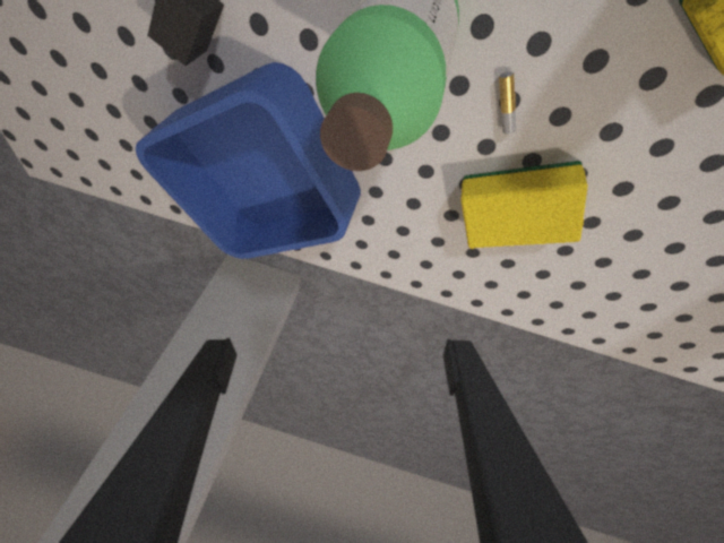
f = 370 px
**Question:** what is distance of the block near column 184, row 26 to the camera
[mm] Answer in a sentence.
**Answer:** Relative to the camera, the block near column 184, row 26 sits at a depth of 266 mm.

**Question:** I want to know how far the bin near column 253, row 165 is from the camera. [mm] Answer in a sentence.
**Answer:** The z-distance from the camera to the bin near column 253, row 165 is 388 mm.

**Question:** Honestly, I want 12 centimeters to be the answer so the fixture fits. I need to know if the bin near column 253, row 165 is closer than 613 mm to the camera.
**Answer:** yes

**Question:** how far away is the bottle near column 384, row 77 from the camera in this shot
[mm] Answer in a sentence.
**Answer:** The camera sees the bottle near column 384, row 77 at a depth of 161 mm.

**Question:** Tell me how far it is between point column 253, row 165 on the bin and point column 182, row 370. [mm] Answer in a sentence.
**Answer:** The 3D distance between point column 253, row 165 on the bin and point column 182, row 370 comes to 1363 mm.

